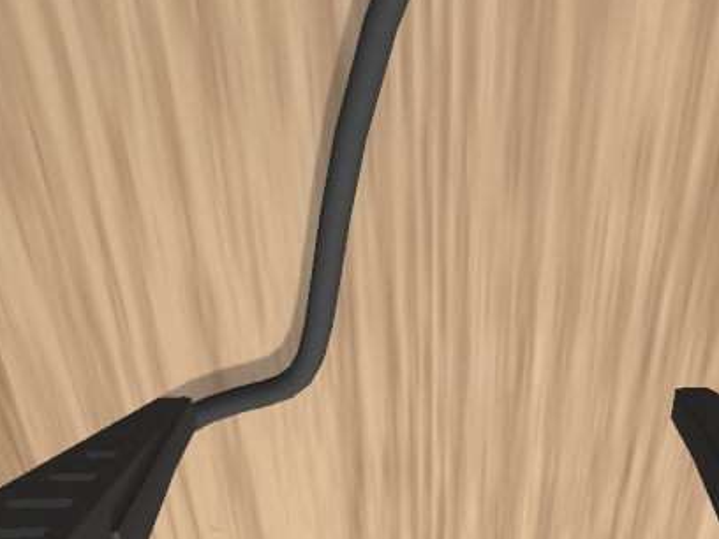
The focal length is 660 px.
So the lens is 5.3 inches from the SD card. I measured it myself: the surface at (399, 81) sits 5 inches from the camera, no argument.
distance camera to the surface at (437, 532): 7 inches
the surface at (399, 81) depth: 5 inches
